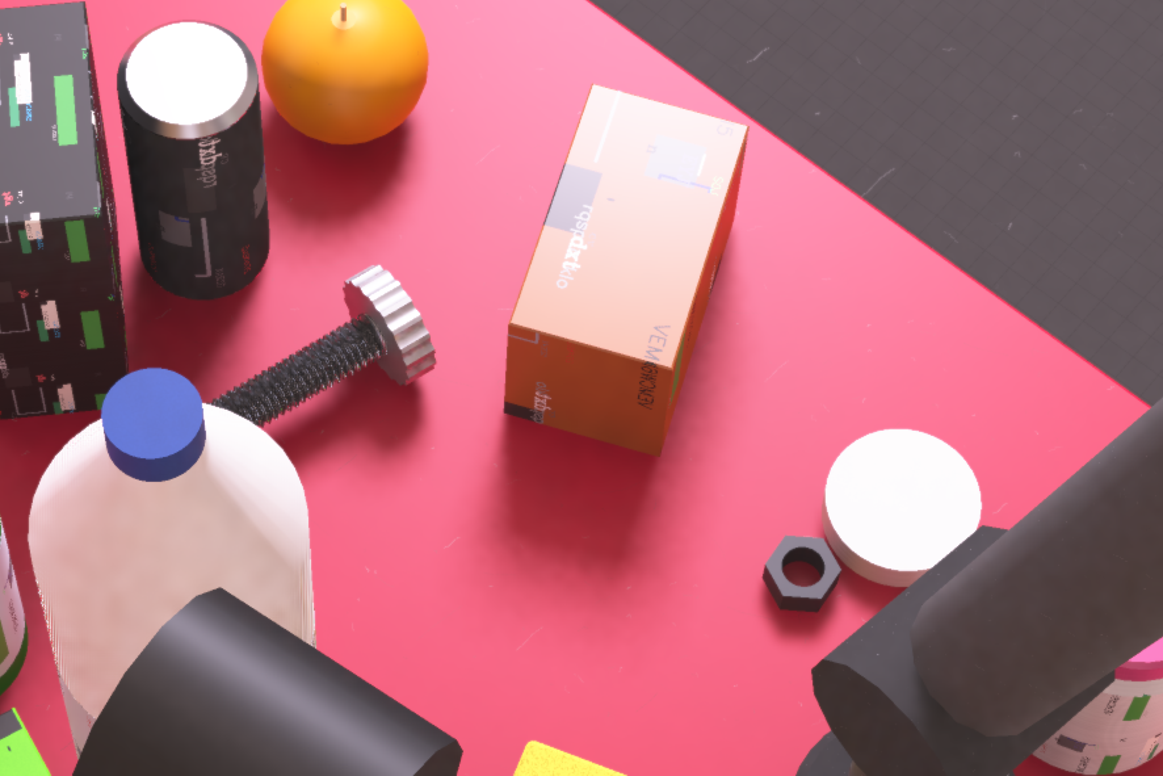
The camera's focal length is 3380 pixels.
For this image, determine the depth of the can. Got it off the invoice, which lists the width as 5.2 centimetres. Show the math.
Physical size = 5.2 cm (as stated)
Edge pixels: (127, 165), (263, 154)
Size in the image = sqrt((263 - 127)**2 + (165 - 154)**2) = 136 px
Depth = focal length * physical size / size in the image = 3380 * 5.2 / 136 = 129.2 cm
